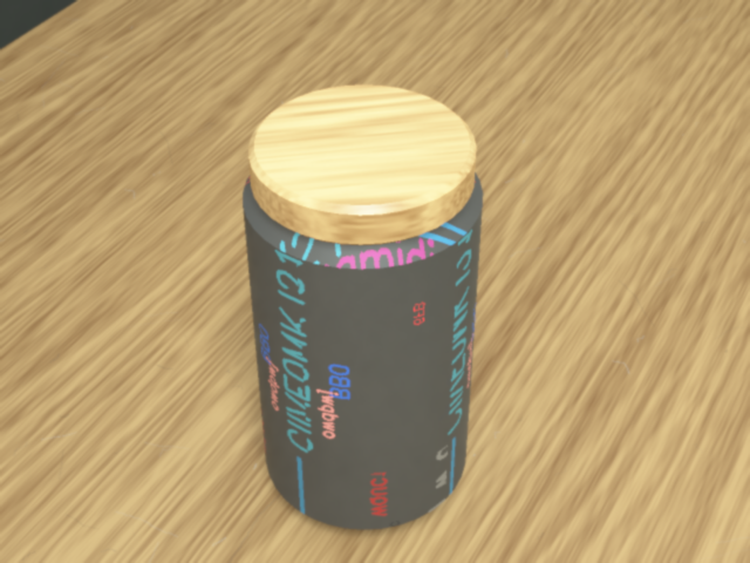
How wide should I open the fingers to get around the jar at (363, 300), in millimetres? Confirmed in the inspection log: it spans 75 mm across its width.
75 mm
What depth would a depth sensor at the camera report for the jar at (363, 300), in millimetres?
Roughly 382 mm
